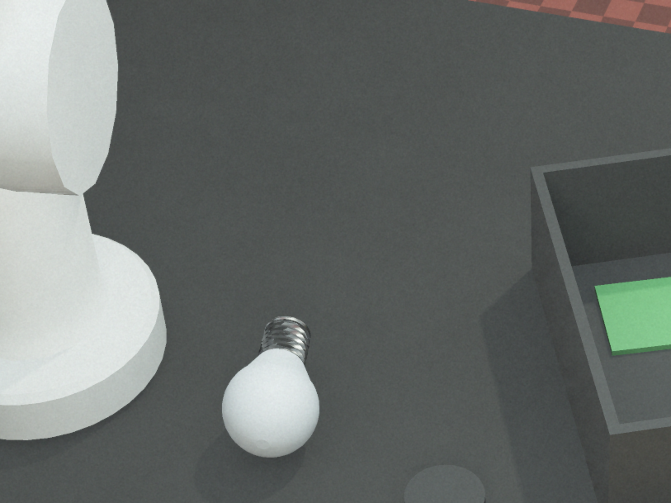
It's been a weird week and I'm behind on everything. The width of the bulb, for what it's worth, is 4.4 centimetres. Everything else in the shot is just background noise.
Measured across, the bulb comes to 4.4 centimetres.
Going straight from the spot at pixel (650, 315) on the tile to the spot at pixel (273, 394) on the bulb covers 22 centimetres.
